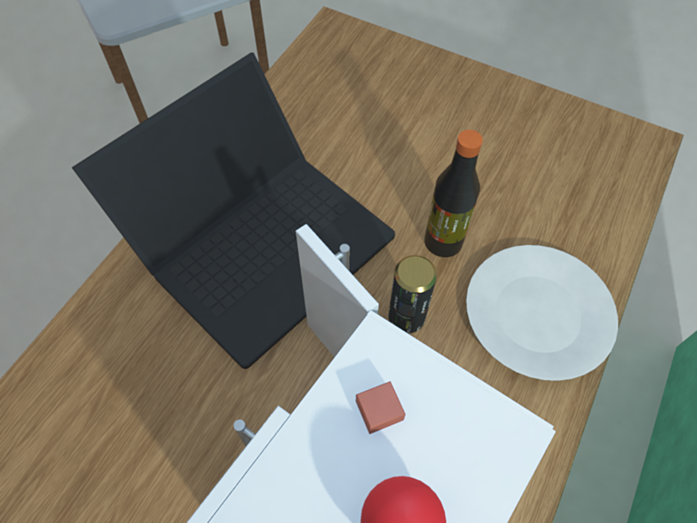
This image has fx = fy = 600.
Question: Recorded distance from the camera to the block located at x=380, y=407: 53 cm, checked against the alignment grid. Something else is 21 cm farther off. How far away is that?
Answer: That comes to 74 cm.

